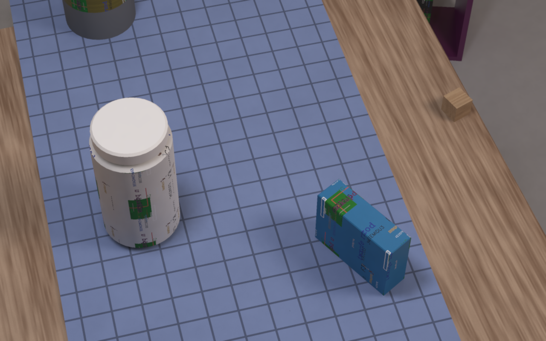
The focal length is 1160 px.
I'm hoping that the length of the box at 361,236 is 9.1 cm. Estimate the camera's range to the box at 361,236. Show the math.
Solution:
Physical span ≈ 10.4 cm
Edges: (317, 198), (405, 273)
Span in the image = sqrt((405 - 317)^2 + (273 - 198)^2) = 116 px
Distance from the camera = focal length * physical span / span in the image = 1160 * 10.4 / 116 = 104.0 cm
